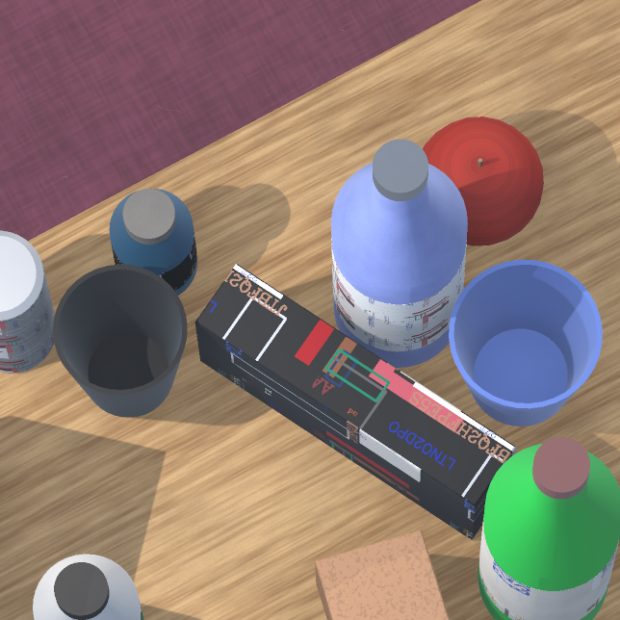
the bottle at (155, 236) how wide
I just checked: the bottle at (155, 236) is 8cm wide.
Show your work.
Actual span = 8.0 cm (your figure)
There's nothing to calculate: the width is 8.0 cm.
